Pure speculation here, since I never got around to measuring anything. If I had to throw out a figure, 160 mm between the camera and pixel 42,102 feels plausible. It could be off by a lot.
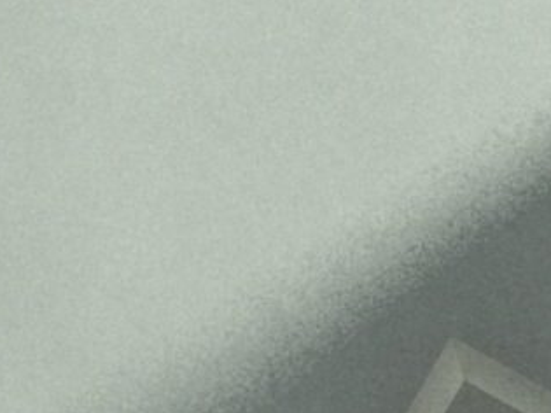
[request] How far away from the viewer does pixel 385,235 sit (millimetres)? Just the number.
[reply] 198
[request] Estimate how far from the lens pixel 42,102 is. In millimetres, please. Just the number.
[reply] 215
